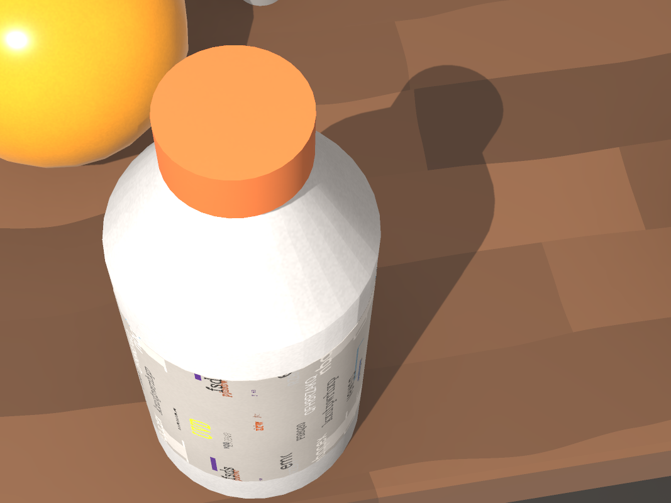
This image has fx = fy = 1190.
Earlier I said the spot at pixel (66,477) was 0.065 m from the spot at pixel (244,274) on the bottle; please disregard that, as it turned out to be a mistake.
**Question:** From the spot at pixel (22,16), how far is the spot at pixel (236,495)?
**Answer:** 0.139 m

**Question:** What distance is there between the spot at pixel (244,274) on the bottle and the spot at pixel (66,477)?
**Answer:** 0.123 m

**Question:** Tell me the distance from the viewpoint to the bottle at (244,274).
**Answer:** 0.228 m

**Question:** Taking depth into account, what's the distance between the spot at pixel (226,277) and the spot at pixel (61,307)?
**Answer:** 0.133 m

